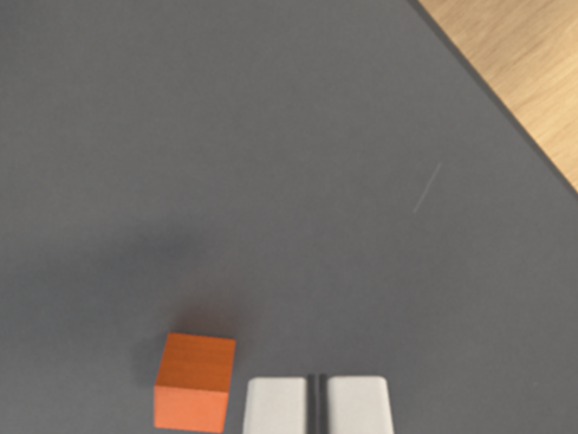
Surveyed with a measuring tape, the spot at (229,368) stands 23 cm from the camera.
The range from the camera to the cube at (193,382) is 22 cm.
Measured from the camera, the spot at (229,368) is 23 cm away.
